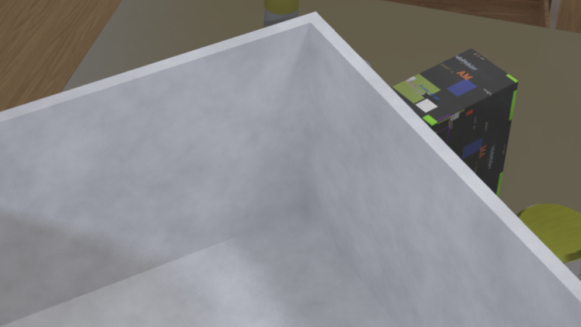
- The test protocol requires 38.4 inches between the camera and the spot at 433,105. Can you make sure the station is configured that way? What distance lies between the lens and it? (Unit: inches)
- 42.8 inches
